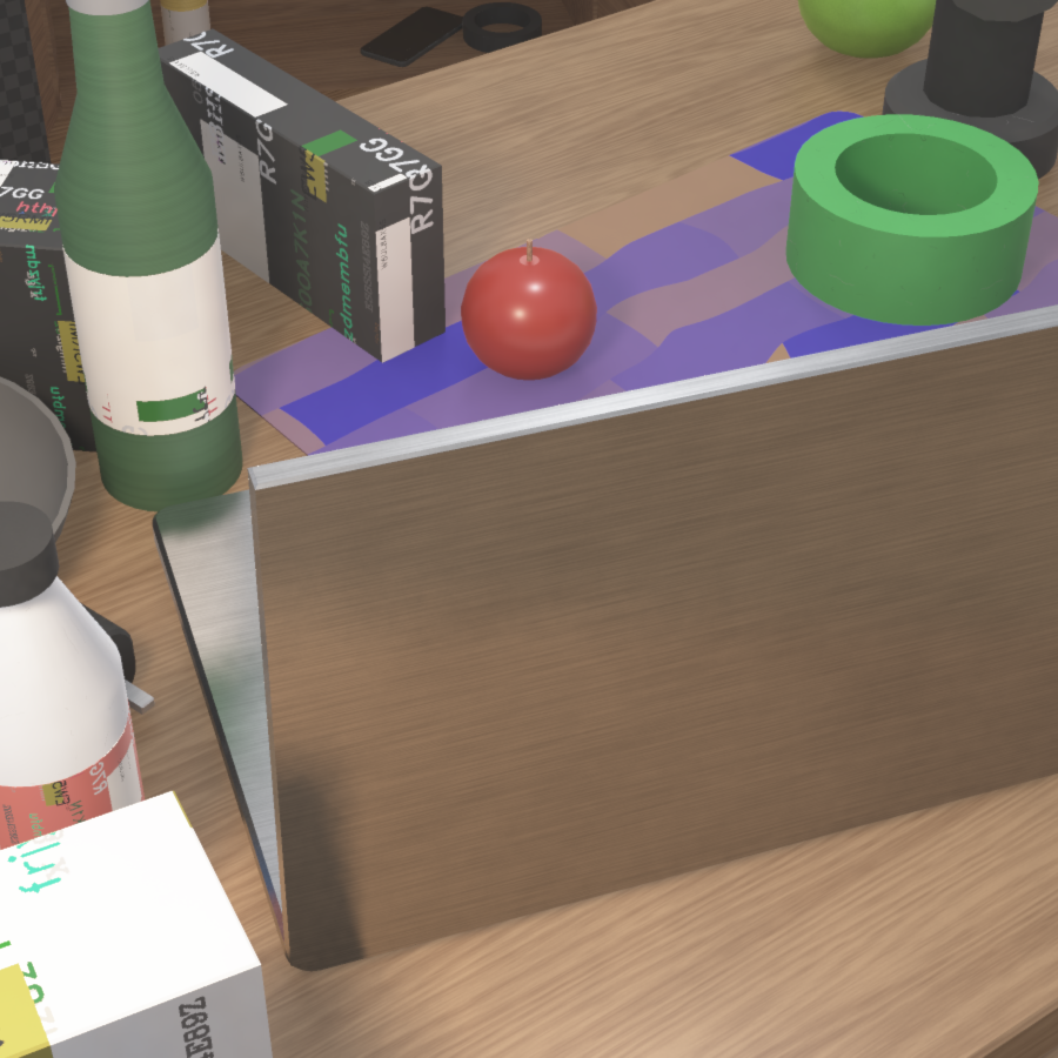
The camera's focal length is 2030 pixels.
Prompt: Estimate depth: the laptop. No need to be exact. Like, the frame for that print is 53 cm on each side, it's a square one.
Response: I'd estimate 59 cm.

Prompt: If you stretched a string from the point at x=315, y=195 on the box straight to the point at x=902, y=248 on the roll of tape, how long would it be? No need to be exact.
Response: I get 27 cm.

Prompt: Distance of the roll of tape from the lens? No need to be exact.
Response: About 92 cm.

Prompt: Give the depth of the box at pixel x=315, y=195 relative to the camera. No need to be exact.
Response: I'd estimate 90 cm.

